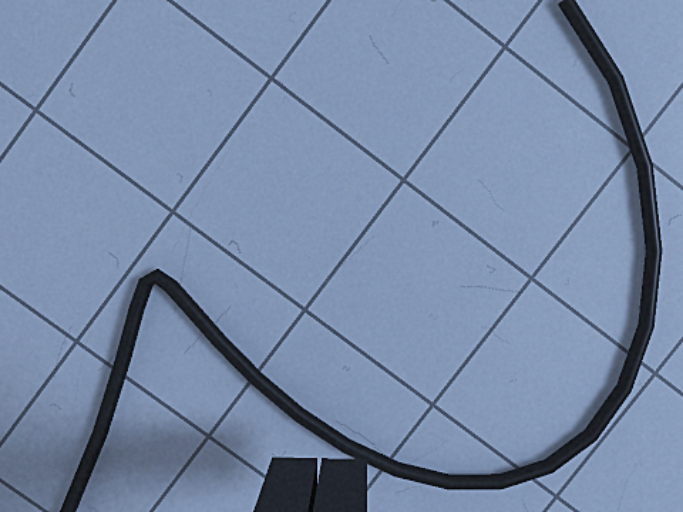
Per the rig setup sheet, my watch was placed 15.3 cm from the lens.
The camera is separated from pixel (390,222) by 18.2 cm.
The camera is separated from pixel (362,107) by 18 cm.
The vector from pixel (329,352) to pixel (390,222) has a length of 3.6 cm.
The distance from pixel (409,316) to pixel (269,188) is 4.8 cm.
